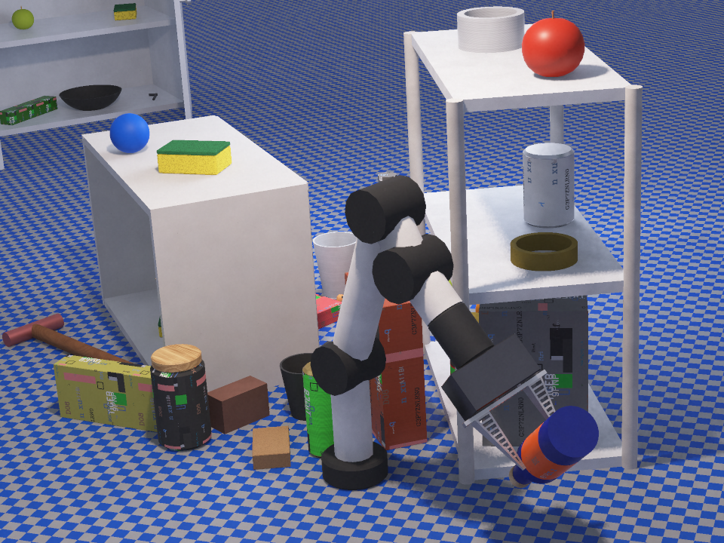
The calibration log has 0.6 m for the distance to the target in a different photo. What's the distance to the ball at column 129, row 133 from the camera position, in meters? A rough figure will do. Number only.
2.4
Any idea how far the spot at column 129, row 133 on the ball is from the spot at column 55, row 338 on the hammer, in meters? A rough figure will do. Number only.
0.4
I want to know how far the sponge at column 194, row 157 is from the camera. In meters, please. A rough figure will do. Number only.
2.3
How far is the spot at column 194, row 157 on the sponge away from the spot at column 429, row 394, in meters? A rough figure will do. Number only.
0.5
